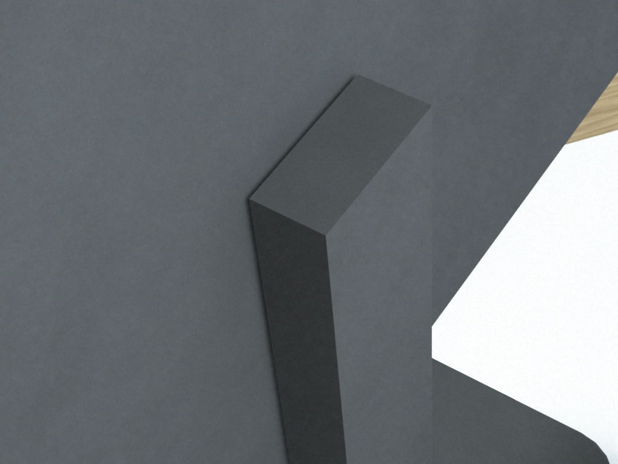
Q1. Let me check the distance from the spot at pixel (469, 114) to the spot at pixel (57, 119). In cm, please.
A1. It's about 24.2 centimetres.

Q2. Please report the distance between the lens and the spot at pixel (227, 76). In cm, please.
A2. About 35.6 centimetres.

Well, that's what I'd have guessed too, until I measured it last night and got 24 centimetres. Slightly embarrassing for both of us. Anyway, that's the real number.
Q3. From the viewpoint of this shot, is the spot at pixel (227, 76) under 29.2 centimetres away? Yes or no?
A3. Yes

